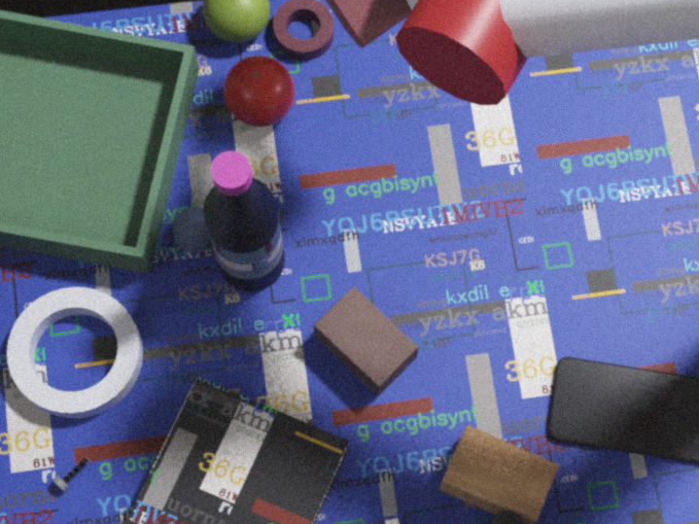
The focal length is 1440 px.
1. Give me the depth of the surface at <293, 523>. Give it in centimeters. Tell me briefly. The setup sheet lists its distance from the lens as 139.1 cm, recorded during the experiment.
139.1 cm, going by the figure you gave.
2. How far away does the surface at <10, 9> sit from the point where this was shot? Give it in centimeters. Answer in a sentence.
The depth is 201 cm.
